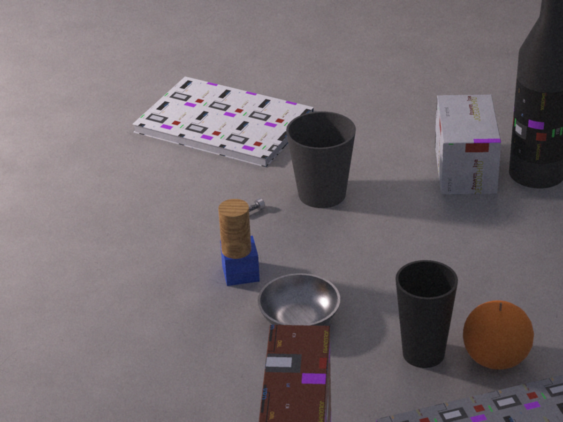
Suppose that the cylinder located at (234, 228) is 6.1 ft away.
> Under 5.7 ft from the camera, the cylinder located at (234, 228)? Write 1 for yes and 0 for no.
0
